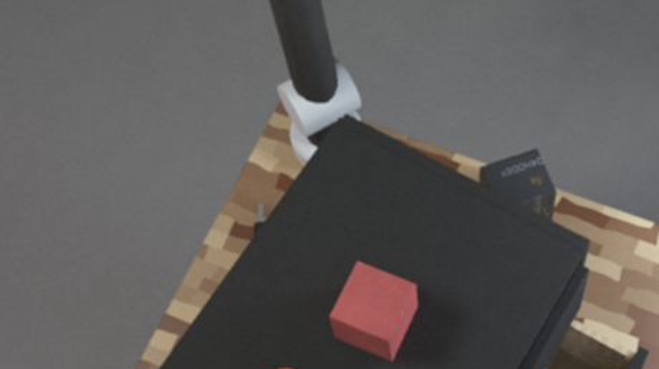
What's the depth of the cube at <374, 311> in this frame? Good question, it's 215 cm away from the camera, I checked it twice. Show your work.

Distance from the camera = 215.0 cm, as given
There's nothing to calculate: the depth is 215.0 cm.
